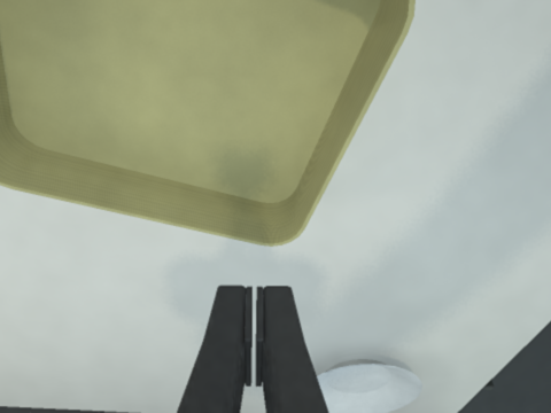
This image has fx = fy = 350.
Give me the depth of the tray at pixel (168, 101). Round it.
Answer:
22 centimeters
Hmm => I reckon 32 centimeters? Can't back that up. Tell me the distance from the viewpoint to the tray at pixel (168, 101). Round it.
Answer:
22 centimeters
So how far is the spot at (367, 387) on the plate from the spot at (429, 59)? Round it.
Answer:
42 centimeters
